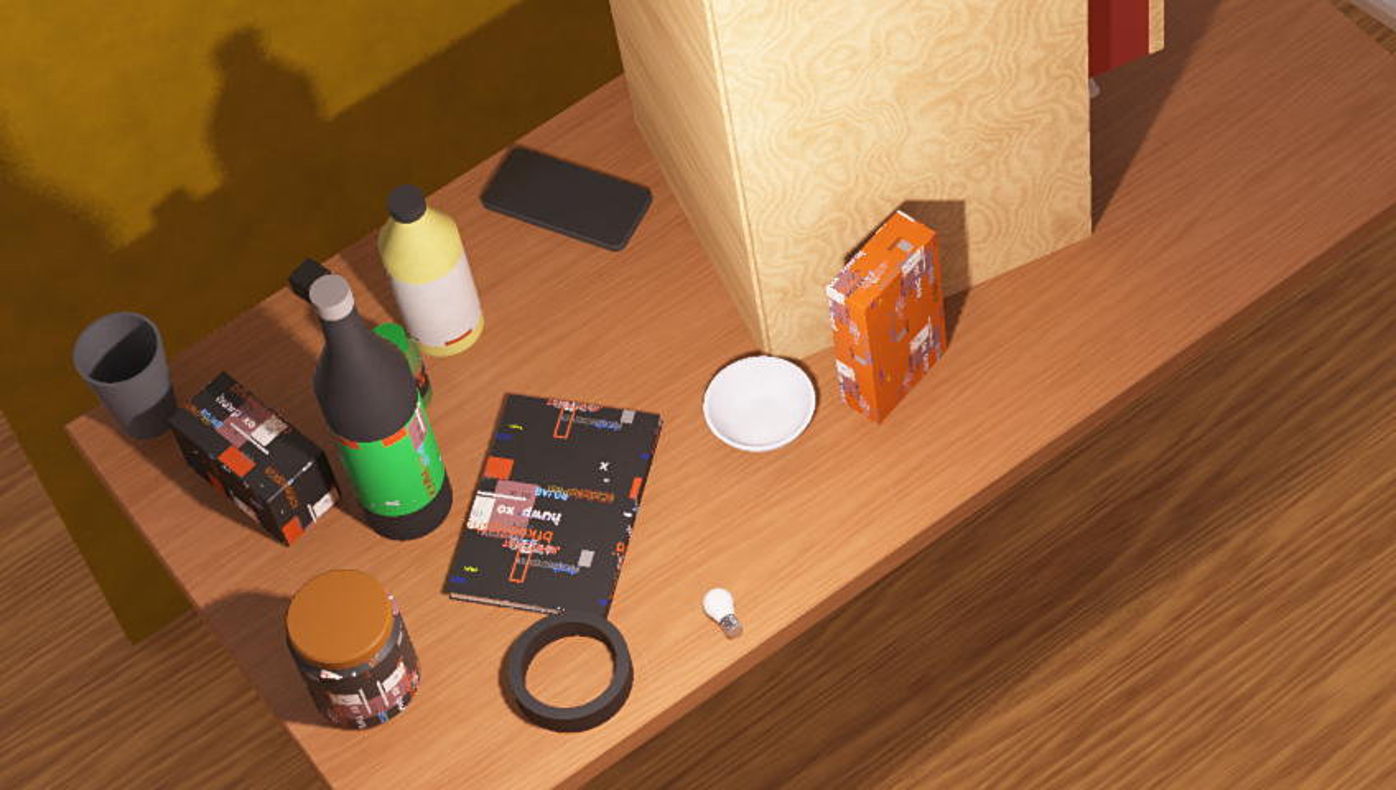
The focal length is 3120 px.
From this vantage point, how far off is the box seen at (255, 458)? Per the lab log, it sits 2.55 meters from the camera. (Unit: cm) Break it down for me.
Distance: about 255.0 cm (your figure)
Answer: 255.0 cm
